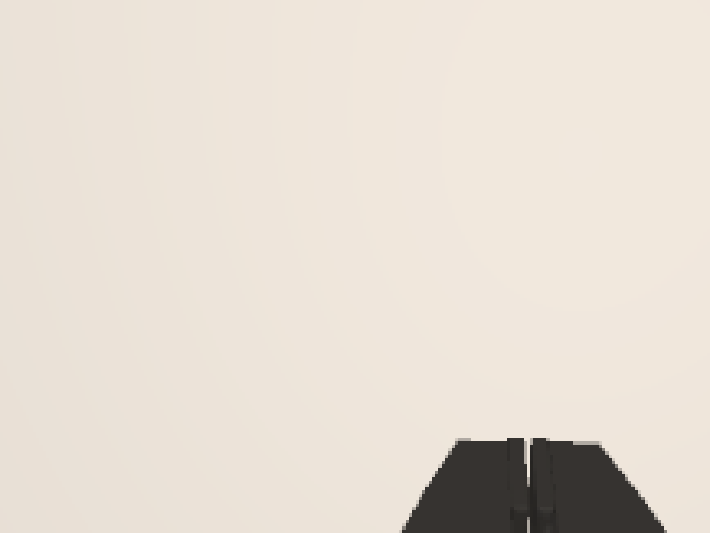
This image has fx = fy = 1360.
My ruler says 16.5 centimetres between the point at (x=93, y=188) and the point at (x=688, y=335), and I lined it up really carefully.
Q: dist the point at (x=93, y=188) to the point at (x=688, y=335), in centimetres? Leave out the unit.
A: 16.5
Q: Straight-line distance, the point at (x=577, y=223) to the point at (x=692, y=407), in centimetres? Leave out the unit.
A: 6
